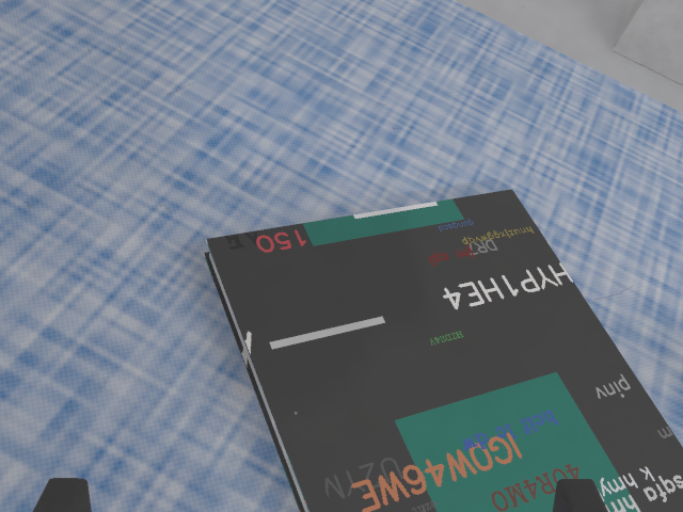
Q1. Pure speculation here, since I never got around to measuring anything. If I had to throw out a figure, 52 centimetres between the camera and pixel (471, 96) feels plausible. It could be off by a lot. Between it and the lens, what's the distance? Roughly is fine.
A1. Around 42 centimetres.

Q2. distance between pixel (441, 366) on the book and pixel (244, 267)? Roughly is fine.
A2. Around 8 centimetres.

